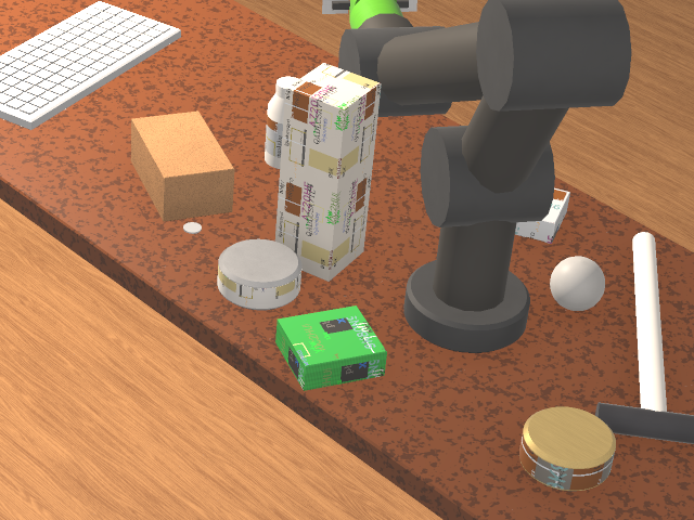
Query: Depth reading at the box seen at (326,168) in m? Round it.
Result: Approx. 1.7 m.
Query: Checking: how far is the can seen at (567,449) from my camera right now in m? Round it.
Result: Approx. 1.5 m.
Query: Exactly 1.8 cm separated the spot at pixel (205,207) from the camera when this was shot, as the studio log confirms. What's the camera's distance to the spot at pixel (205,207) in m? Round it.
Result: 1.8 cm can't be right. It looks like about 1.8 m.
